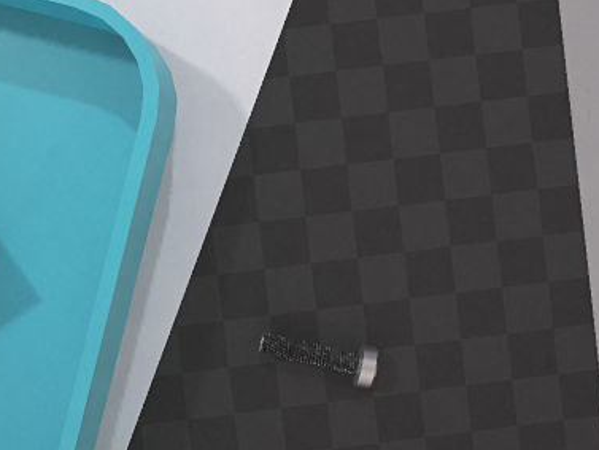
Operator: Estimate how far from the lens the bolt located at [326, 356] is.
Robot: 28.4 cm.
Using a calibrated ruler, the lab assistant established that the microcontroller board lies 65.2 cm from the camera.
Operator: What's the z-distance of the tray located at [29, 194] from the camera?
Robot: 28.3 cm.
